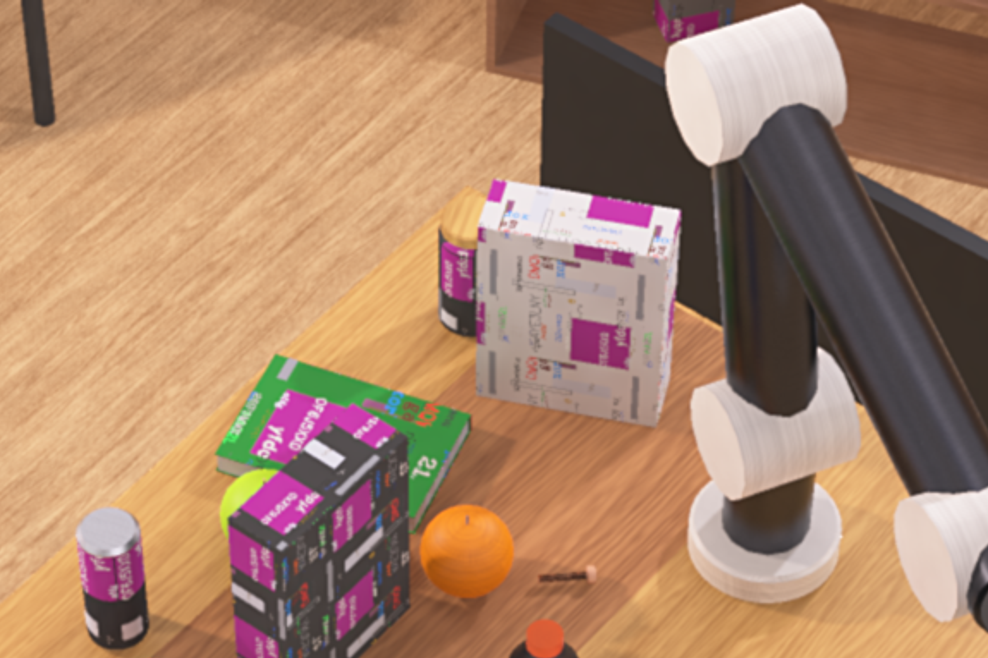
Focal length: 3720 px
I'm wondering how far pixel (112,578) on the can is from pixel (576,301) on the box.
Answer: 48 centimeters.
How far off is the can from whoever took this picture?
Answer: 307 centimeters.
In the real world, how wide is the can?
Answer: 5 centimeters.
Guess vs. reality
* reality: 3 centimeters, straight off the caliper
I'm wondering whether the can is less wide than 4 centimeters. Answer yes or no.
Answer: Yes.
